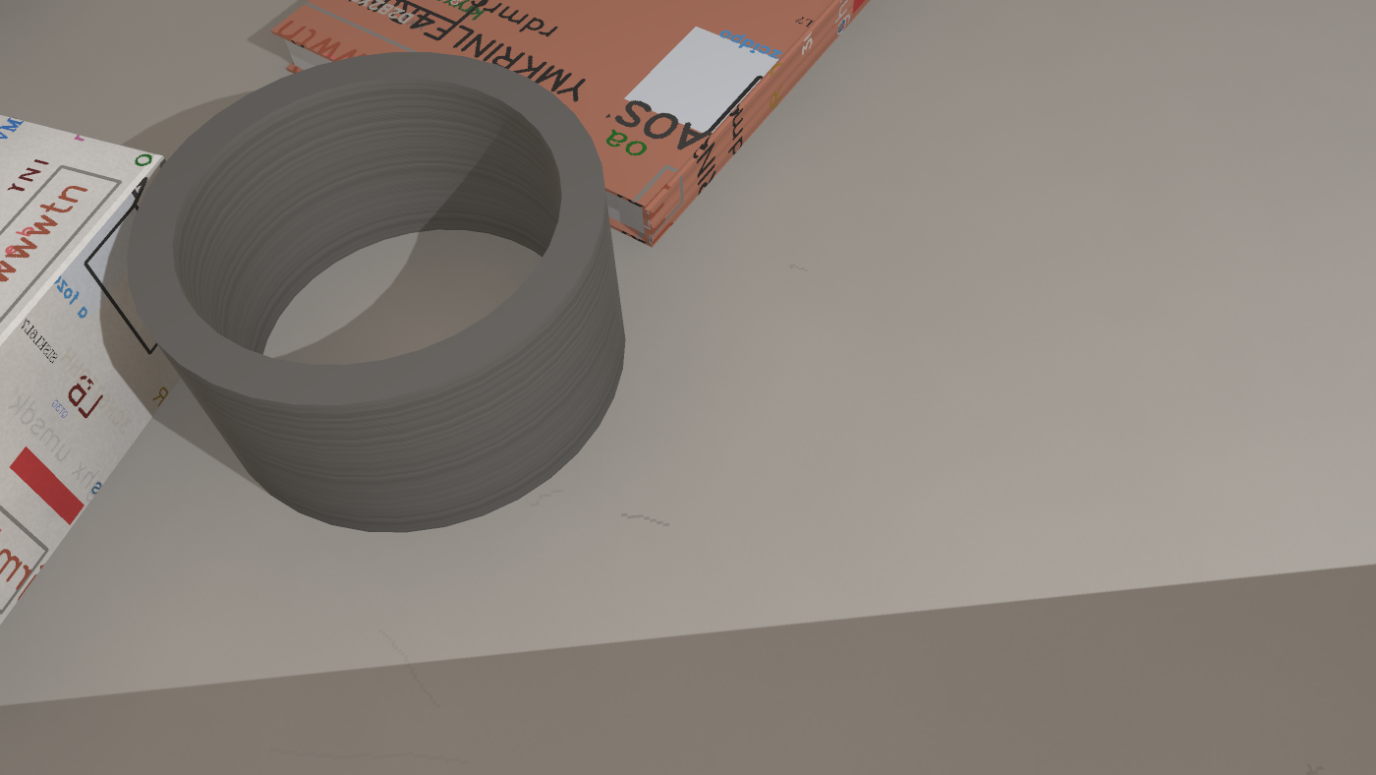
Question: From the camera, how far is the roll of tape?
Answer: About 0.267 m.

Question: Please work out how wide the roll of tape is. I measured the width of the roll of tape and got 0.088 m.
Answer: 0.088 m.

